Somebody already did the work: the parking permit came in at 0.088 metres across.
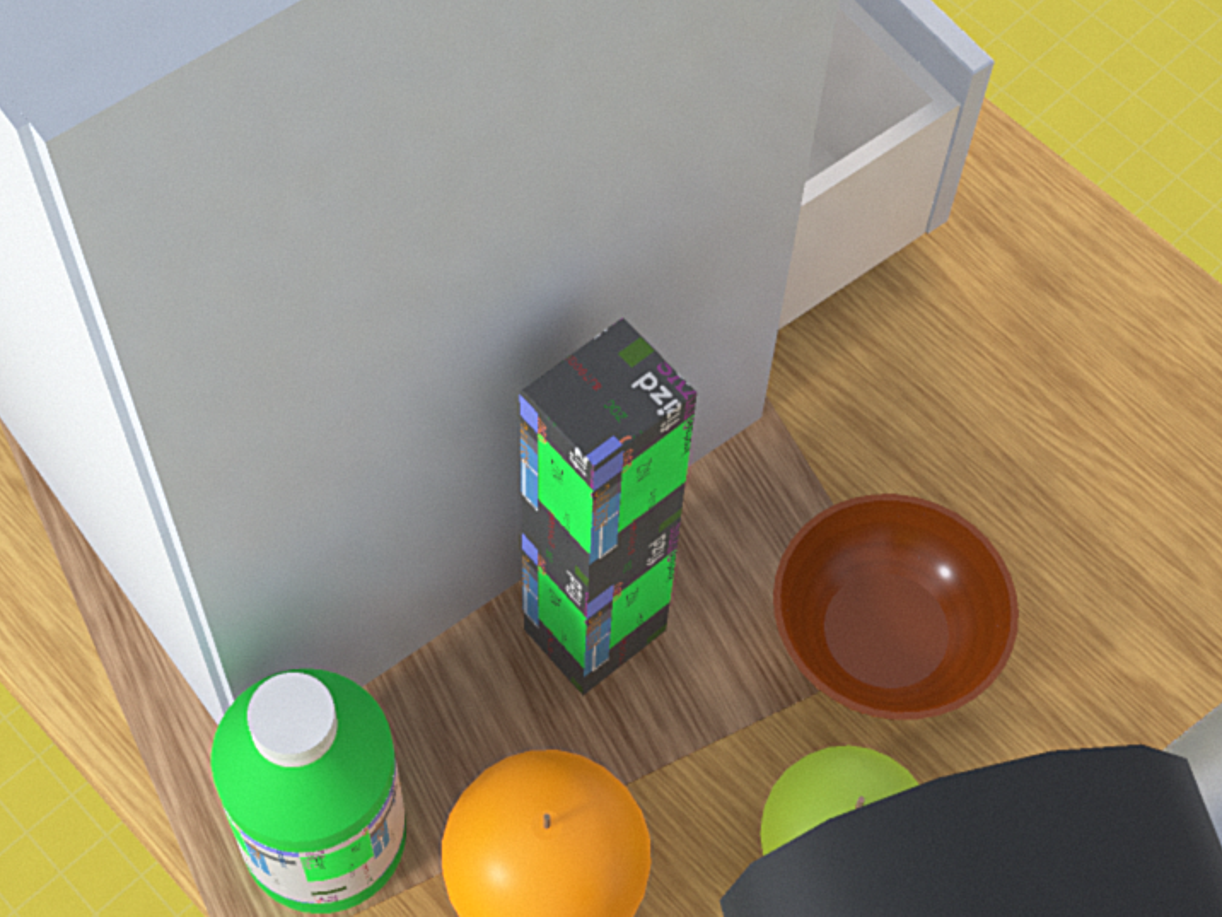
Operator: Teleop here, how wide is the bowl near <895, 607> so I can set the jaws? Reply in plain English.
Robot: Around 0.1 metres across.
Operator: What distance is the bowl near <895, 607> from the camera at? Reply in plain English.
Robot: Maybe 0.922 metres.
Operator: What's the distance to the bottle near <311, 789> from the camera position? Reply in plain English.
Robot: Roughly 0.77 metres.
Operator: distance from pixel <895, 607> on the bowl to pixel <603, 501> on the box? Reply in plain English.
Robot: Close to 0.218 metres.
